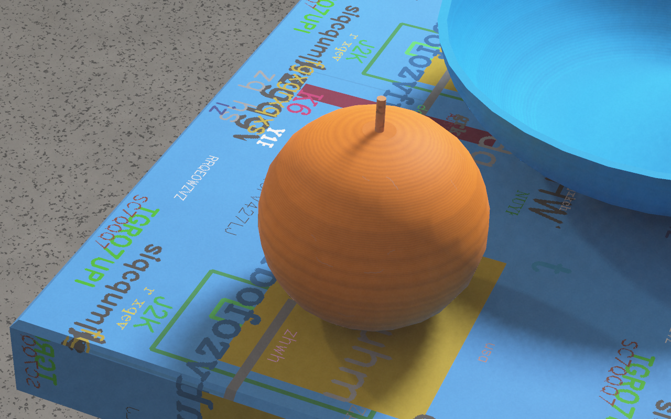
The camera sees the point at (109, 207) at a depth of 166.3 centimetres.
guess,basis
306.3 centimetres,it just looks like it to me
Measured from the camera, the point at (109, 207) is 166.3 centimetres away.
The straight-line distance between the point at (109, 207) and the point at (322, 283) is 126 centimetres.
